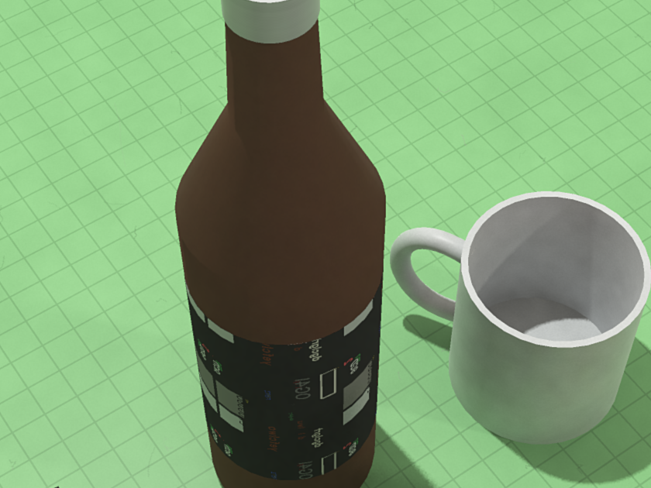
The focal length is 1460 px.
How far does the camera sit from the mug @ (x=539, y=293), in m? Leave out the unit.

0.71

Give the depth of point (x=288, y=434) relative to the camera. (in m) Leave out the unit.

0.59

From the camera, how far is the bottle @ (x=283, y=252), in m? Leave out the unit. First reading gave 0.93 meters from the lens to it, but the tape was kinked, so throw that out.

0.49

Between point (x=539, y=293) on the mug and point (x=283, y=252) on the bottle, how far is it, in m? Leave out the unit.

0.25

